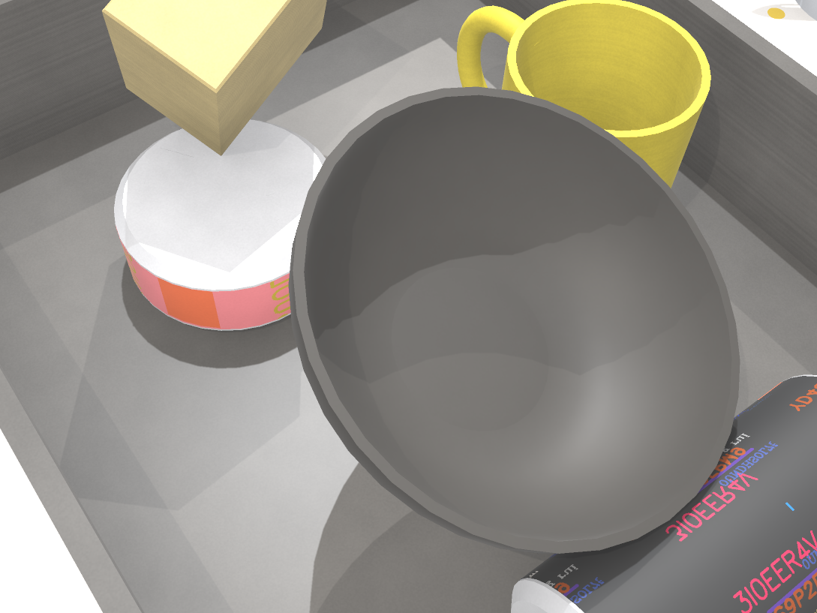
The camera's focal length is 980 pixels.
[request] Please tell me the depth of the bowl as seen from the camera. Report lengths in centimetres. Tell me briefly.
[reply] The depth is 32 cm.
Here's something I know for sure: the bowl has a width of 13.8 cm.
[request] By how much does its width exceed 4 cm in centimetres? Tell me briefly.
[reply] That comes to 9.8 cm.
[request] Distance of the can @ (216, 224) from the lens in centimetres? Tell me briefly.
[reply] Depth: 36 cm.
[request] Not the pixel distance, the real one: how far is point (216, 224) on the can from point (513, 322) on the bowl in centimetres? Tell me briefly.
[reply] 11.7 cm
